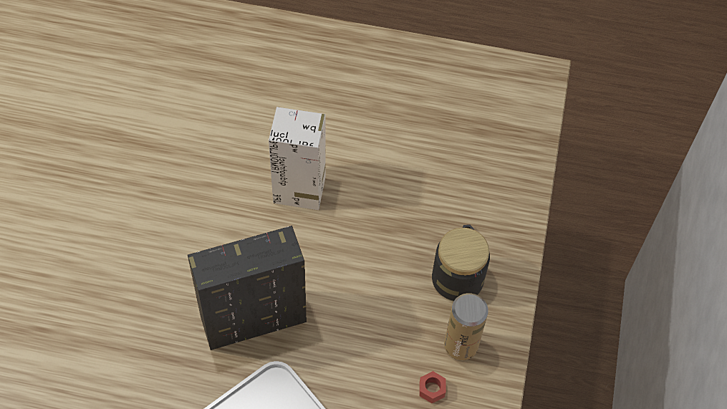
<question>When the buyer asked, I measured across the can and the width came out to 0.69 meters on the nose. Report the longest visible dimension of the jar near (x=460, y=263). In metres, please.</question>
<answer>roughly 0.12 meters</answer>
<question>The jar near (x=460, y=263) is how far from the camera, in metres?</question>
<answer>roughly 1.78 meters</answer>
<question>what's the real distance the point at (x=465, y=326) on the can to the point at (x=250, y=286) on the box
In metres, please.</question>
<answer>roughly 0.32 meters</answer>
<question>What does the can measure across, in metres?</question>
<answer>That 0.69 meters doesn't fit this picture. I'd estimate 0.05 meters.</answer>
